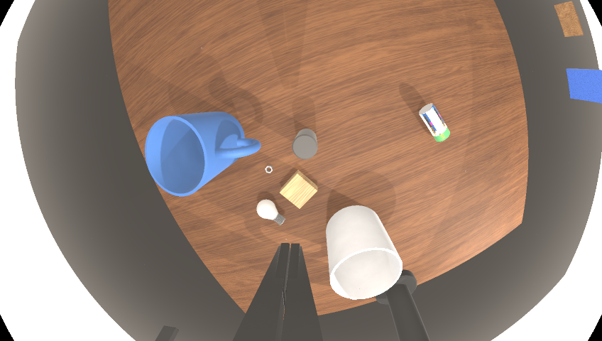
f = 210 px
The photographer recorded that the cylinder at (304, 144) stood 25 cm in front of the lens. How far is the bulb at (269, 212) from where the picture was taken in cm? 33 cm.
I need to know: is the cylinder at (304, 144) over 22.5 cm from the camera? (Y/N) Y.
